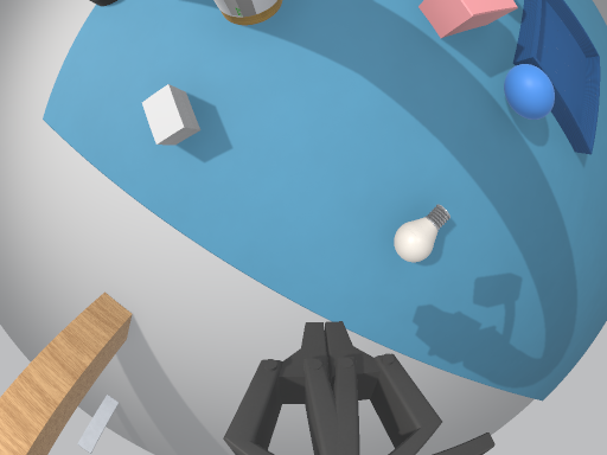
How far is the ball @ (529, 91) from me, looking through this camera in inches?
About 4.7 in.

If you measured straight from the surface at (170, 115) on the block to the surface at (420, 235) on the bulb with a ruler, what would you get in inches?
About 8.2 in.

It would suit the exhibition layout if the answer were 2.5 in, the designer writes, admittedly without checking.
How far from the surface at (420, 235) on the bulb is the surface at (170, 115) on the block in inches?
About 8.2 in.

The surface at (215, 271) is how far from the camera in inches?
About 35.3 in.

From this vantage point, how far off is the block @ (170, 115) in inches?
About 5.7 in.

